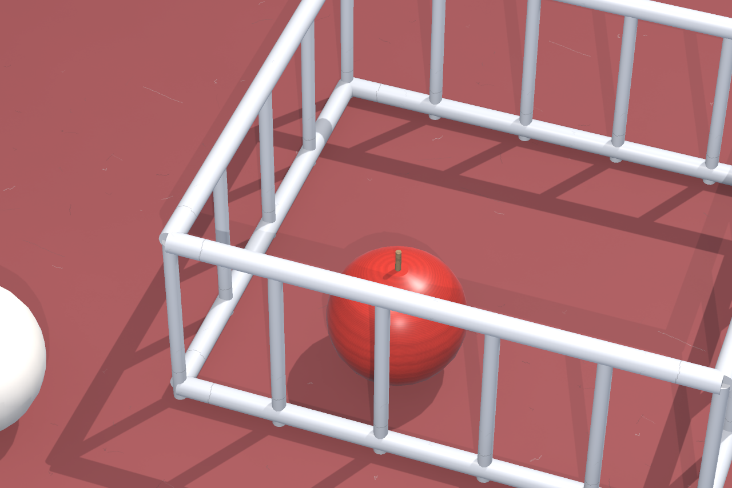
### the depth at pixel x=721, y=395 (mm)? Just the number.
878

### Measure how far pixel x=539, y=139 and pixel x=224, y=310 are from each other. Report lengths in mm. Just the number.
188

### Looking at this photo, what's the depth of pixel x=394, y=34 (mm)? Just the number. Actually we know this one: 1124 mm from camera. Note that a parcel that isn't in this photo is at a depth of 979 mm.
1124

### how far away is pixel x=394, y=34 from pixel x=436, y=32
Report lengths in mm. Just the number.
83

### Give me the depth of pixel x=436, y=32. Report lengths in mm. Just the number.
1043

